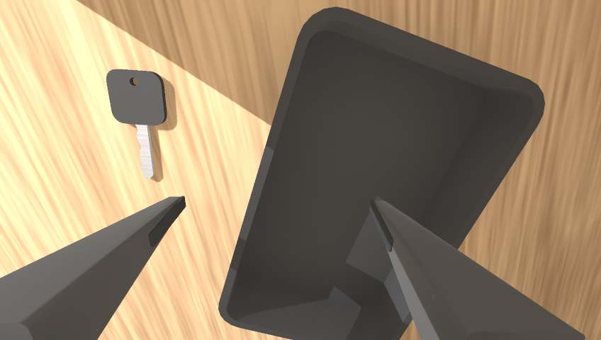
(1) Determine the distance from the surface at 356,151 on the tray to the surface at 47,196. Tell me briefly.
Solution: Just about 18.4 cm.
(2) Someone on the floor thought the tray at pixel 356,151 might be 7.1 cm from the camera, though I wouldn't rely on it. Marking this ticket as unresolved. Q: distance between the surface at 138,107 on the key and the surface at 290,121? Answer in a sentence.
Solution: It comes to 7.9 cm.
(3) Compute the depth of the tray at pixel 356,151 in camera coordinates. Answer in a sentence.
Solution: That's 15.3 cm.
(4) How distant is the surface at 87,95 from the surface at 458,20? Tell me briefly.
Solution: Estimated: 19.1 cm.
